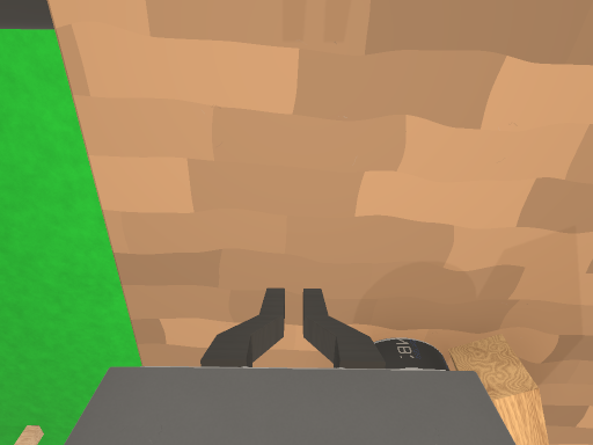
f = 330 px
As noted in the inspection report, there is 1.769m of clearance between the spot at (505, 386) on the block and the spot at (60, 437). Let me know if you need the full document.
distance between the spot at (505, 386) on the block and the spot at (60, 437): 1.769m.
